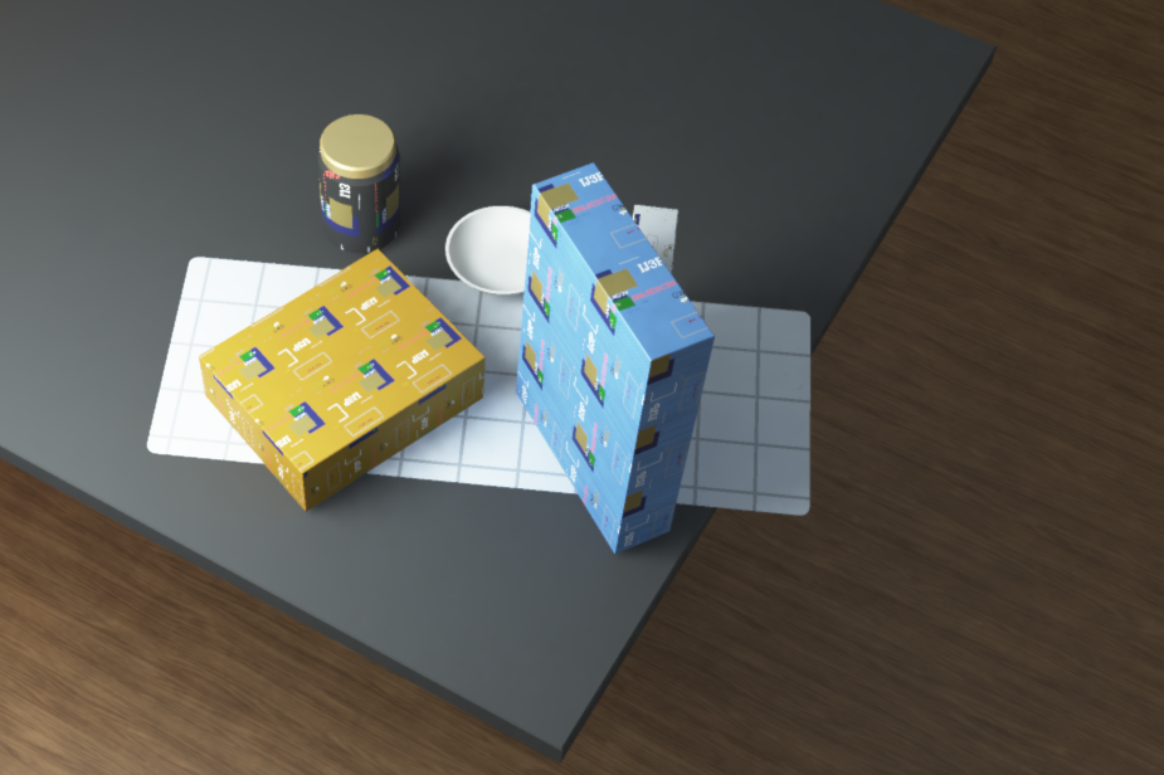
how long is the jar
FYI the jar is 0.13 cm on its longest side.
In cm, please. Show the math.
0.13 cm can't be right, so I'll go by the picture.
Distance ≈ 175.0 cm
Endpoints: (359, 115), (359, 252)
Size in pixels = 252 - 115 = 137 px
Focal length ≈ 1800 px
Physical size = distance · size in pixels / focal length = 175.0 · 137 / 1800 = 13.3 cm
